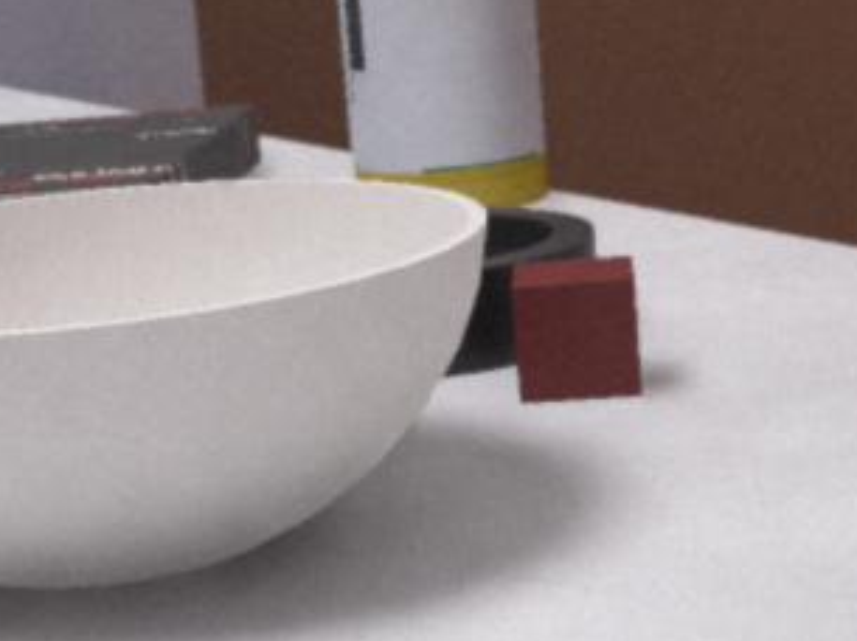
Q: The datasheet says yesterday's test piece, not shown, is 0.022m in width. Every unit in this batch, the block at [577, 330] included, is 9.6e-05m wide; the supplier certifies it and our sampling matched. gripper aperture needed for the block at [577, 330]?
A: About 0.025m, going by the photo. Is 9.6e-05m a typo?
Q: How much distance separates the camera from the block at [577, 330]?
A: 0.5m
